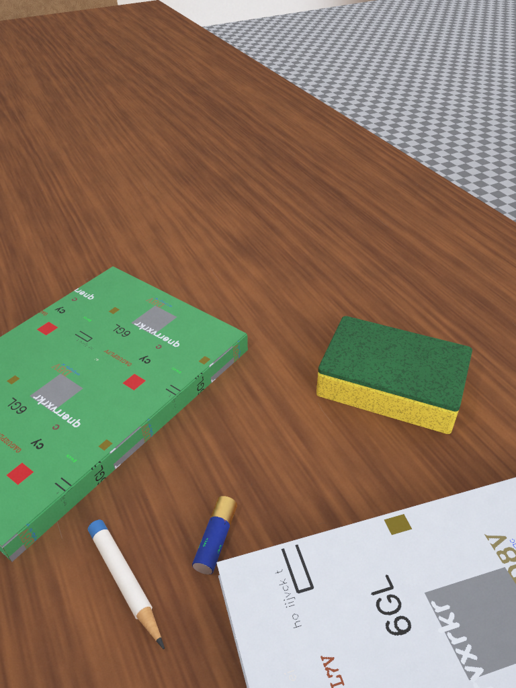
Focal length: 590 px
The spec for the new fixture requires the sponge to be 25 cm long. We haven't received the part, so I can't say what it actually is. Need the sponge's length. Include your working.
Distance: about 46.0 cm
Edges: (326, 351), (463, 391)
Size in pixels = sqrt((463 - 326)^2 + (391 - 351)^2) = 143 px
True size = distance * size in pixels / focal length = 46.0 * 143 / 590 = 11.1 cm
